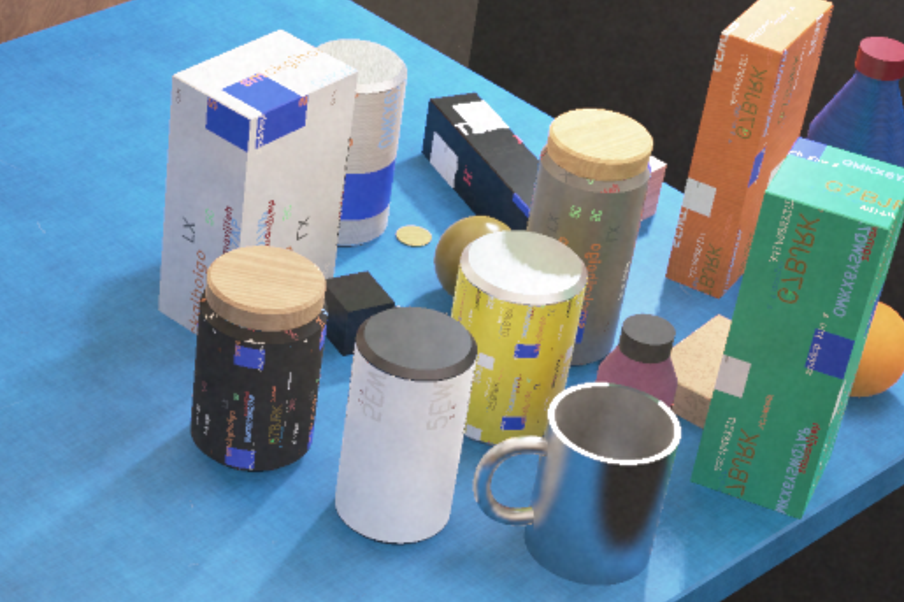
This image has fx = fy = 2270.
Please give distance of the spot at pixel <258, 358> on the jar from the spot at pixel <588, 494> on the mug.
20 centimeters.
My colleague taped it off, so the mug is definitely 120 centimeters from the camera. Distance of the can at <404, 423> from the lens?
119 centimeters.
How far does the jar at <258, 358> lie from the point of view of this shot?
123 centimeters.
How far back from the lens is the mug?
120 centimeters.
